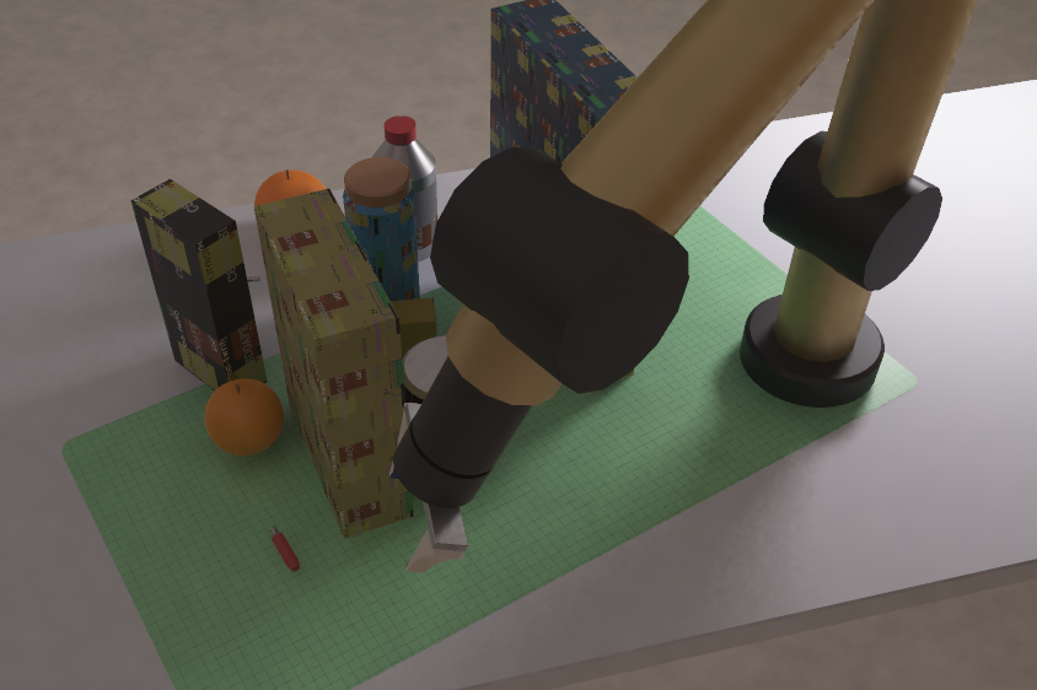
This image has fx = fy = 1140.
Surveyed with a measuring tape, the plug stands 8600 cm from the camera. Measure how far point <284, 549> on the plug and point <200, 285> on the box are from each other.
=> Approximately 22.3 cm.
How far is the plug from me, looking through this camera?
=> It looks closer to 88.9 cm, so I'd double-check that 8600 cm.
